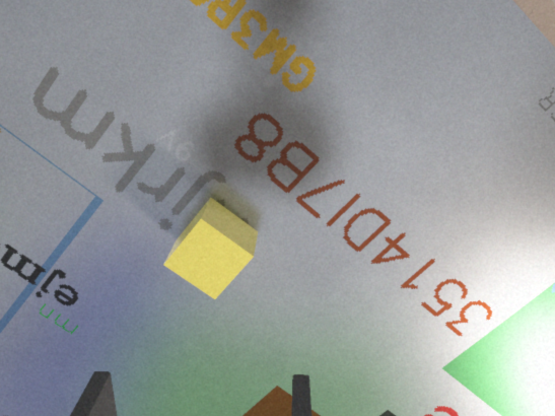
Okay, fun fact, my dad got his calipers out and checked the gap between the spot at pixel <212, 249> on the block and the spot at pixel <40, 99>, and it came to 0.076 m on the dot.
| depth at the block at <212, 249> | 0.157 m |
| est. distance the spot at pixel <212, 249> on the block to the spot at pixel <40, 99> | 0.076 m |
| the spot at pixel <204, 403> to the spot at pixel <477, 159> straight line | 0.15 m |
